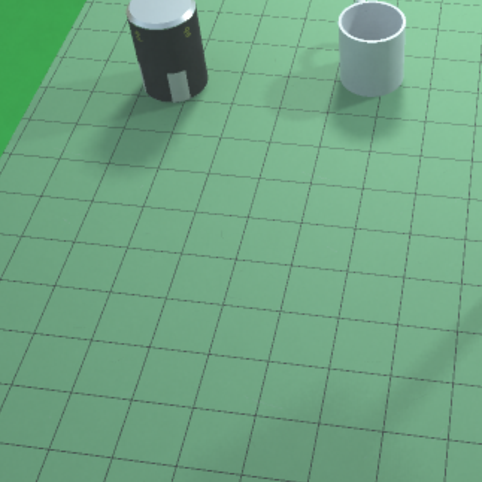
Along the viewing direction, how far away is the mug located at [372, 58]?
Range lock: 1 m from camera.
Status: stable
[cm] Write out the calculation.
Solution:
Distance from the camera = 100.0 cm (given)
Answer: 100.0 cm
